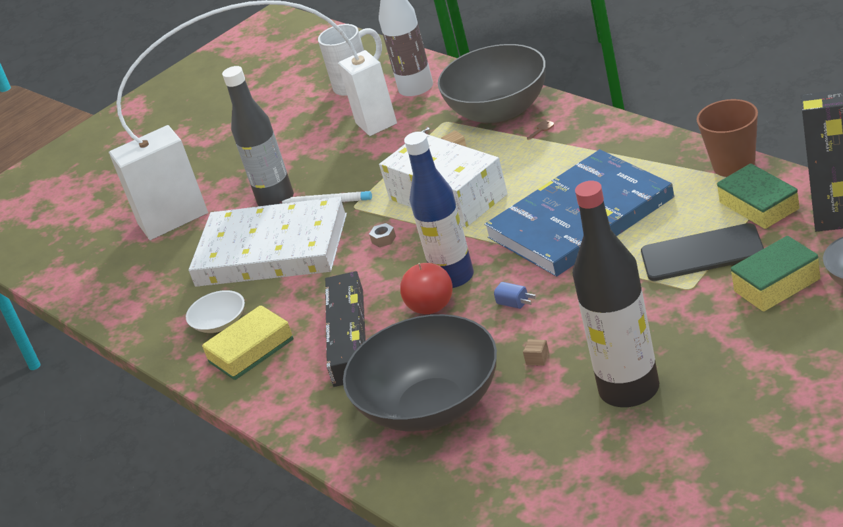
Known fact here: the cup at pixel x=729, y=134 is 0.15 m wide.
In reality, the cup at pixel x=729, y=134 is 0.15 m wide.
